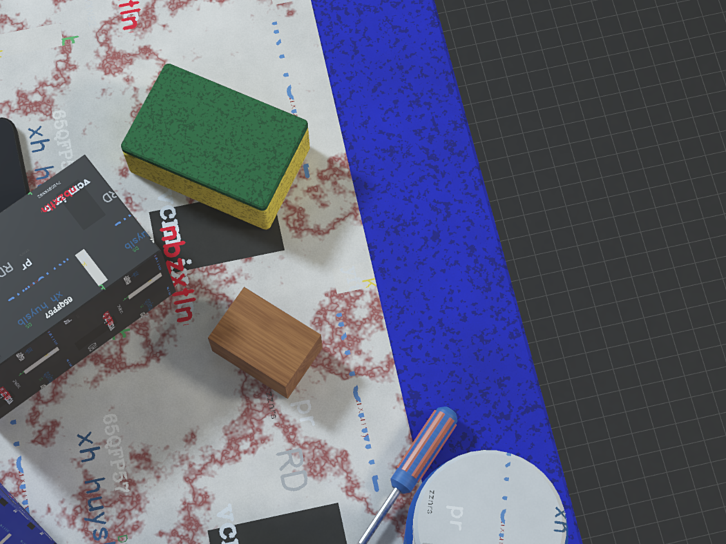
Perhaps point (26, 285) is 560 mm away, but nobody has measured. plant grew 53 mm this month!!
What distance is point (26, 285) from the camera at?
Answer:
840 mm
